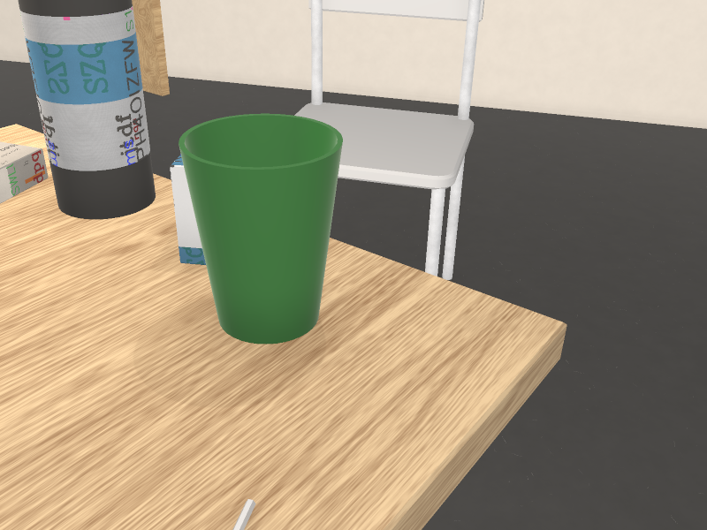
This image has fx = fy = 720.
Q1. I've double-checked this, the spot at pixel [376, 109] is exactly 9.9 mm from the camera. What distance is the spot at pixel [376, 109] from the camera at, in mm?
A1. I think there's been a mix-up: it looks like 1852 mm, not 9.9 mm.

